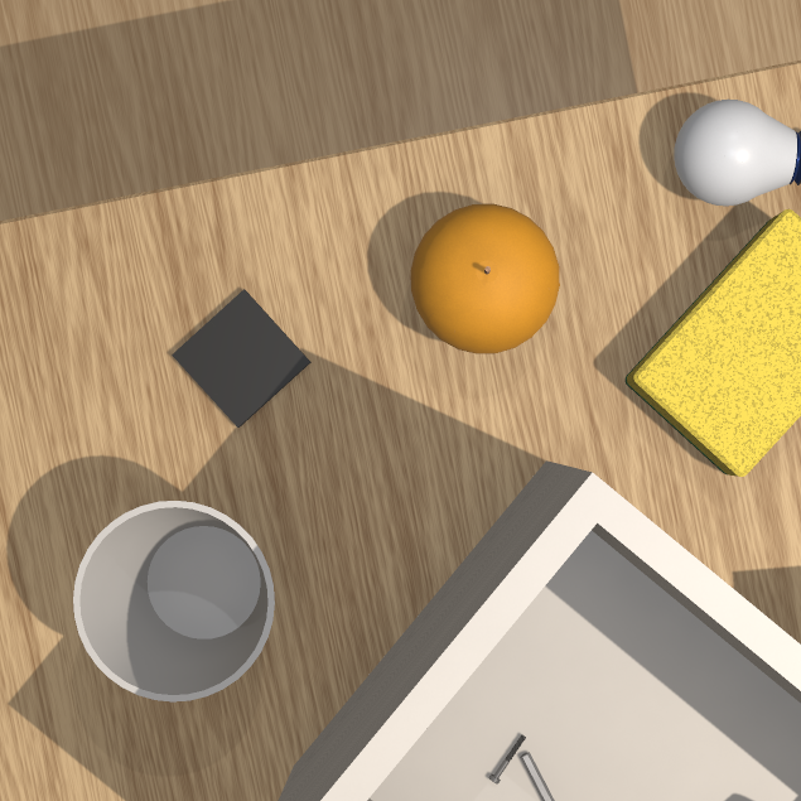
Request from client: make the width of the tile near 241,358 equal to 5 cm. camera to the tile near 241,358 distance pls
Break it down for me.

Physical size: about 4.9 cm
Opposite edges: (205, 391), (277, 325)
Size in the image = sqrt((277 - 205)^2 + (391 - 325)^2) = 98 px
Focal length: about 1430 px
Distance = focal length * physical size / size in the image = 1430 * 4.9 / 98 = 71.5 cm
